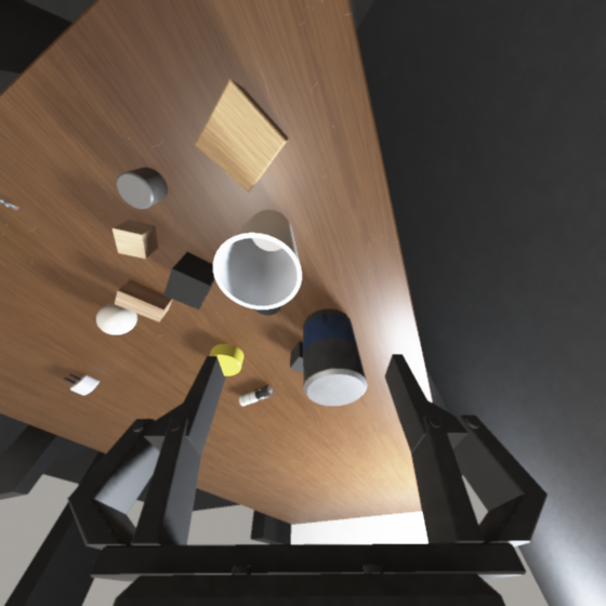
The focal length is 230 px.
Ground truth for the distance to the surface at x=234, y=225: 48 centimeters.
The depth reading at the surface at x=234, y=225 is 48 centimeters.
